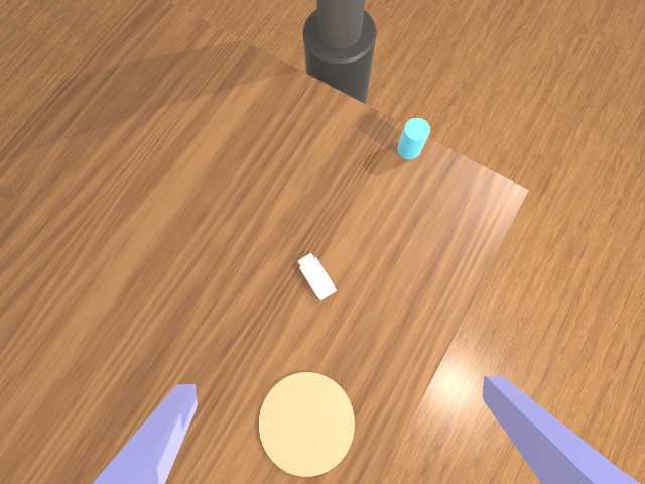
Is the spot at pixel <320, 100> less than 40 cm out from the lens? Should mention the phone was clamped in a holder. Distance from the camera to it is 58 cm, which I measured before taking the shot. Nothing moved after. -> no
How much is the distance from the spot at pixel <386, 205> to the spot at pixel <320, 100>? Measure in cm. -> about 20 cm
